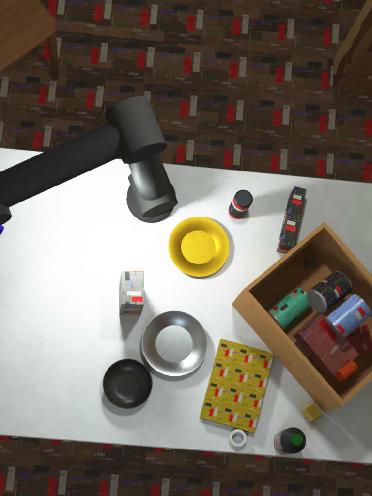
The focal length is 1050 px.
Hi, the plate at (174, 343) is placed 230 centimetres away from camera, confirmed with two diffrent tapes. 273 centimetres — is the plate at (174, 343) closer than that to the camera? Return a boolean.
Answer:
true
